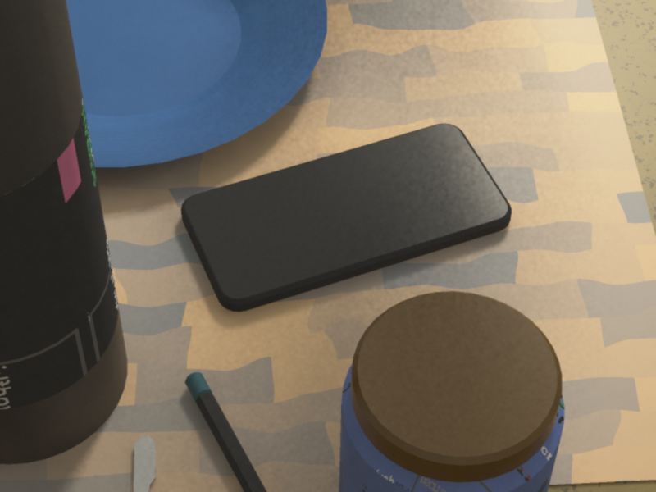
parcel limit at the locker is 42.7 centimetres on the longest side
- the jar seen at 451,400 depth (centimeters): 48.2
